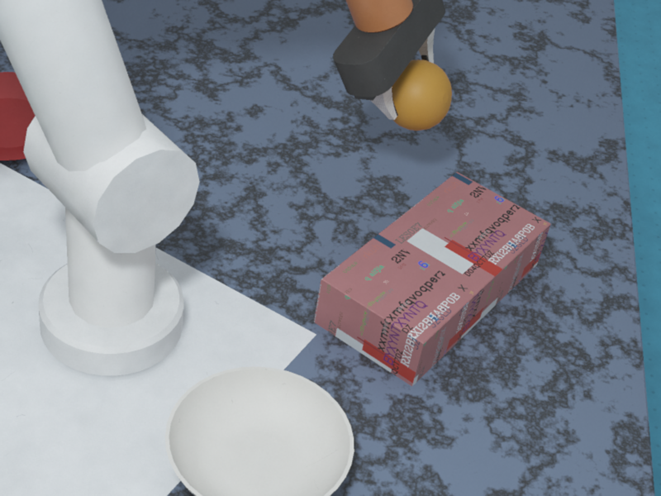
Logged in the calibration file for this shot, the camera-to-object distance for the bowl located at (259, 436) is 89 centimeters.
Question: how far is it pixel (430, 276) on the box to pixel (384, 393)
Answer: A string stretched from pixel (430, 276) on the box to pixel (384, 393) would measure 11 centimeters.

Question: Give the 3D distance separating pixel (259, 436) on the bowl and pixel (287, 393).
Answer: Measured in 3D, the distance from pixel (259, 436) on the bowl to pixel (287, 393) is 4 centimeters.

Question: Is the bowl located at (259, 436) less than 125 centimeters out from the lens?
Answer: yes

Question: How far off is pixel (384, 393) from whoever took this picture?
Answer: The distance between the lens and pixel (384, 393) is 95 centimeters.

